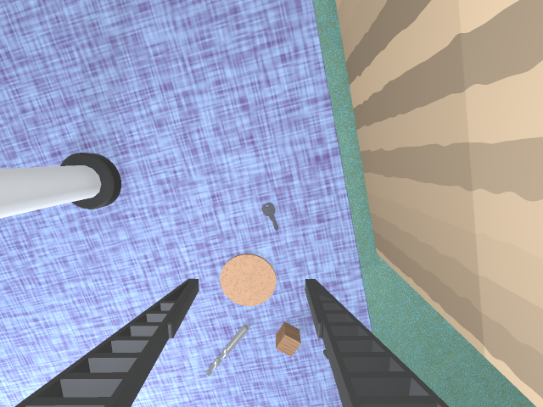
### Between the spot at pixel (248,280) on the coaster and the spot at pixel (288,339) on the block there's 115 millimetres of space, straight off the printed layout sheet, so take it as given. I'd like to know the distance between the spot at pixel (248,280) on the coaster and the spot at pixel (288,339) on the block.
115 millimetres

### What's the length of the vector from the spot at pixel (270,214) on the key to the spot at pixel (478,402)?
Around 1974 millimetres

